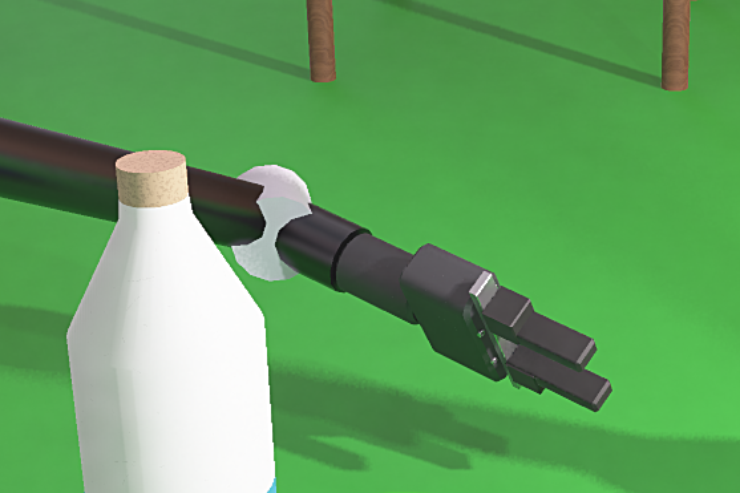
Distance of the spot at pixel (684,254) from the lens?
The spot at pixel (684,254) sits 1476 mm from the camera.
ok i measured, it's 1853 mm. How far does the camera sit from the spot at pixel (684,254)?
The spot at pixel (684,254) sits 1853 mm from the camera.
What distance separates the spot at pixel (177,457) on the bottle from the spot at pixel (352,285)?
The 3D distance between the spot at pixel (177,457) on the bottle and the spot at pixel (352,285) comes to 466 mm.
